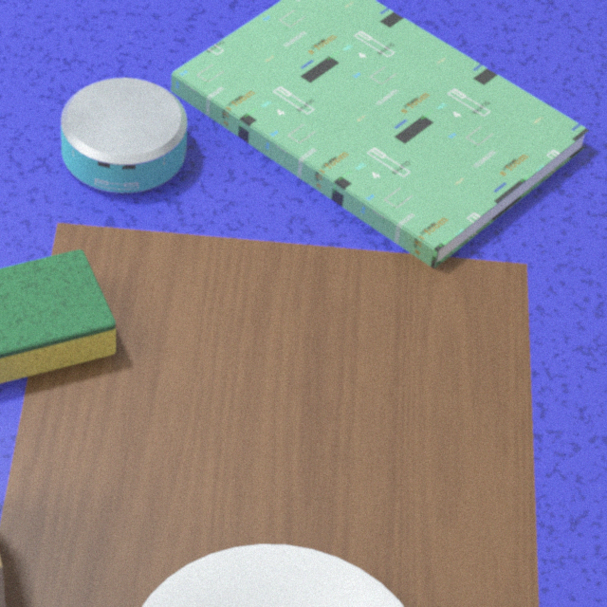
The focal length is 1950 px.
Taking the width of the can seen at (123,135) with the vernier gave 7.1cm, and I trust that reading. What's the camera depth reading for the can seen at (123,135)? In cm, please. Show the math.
True size ≈ 7.1 cm (as stated)
Edges: (62, 135), (186, 135)
Size in pixels = 186 − 62 = 124 px
Distance from the camera = focal length × true size ÷ size in pixels = 1950 × 7.1 ÷ 124 = 111.7 cm
